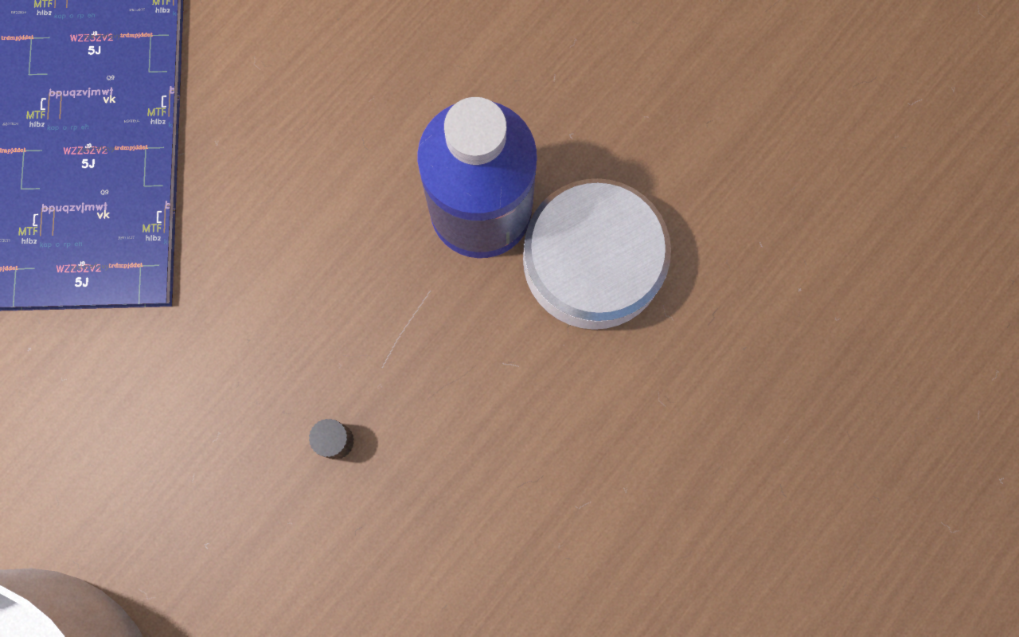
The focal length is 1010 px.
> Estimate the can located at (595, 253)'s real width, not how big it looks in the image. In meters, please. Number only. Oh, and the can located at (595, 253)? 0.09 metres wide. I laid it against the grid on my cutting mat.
0.09
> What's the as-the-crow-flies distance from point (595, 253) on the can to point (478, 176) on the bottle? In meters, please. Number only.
0.11
